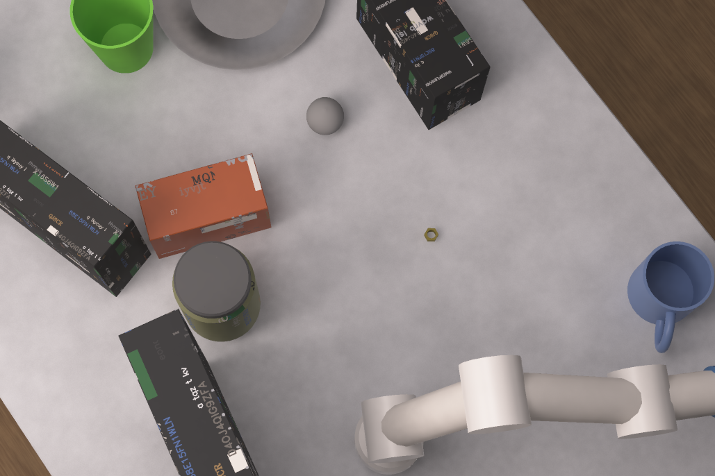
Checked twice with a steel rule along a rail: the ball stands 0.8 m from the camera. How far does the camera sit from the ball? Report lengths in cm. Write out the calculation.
Distance ≈ 80.0 cm (from the question)
Answer: 80.0 cm
